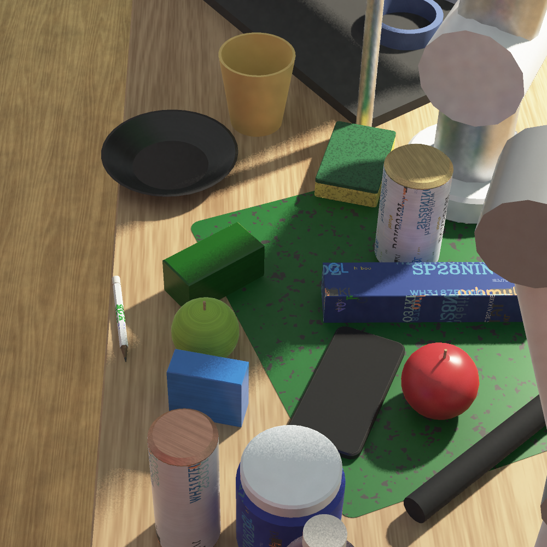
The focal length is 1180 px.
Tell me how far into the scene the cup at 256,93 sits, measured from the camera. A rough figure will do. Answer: 128 centimeters
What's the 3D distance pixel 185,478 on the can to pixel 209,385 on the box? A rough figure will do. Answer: 15 centimeters
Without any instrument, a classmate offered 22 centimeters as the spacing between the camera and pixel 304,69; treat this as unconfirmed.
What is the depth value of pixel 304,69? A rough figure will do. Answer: 141 centimeters
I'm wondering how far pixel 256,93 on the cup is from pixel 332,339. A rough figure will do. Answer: 32 centimeters
